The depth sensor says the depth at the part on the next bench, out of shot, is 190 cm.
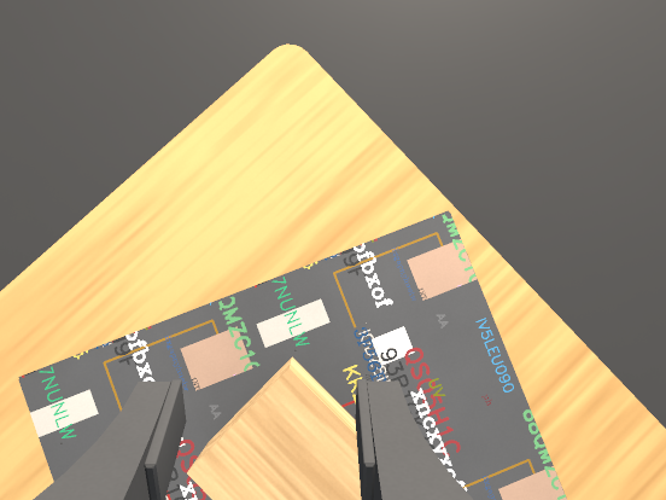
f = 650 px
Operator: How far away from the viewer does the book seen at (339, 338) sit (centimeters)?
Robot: roughly 26.1 cm
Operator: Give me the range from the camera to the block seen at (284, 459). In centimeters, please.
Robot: roughly 21.1 cm
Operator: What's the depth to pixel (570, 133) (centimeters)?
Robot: roughly 28.3 cm
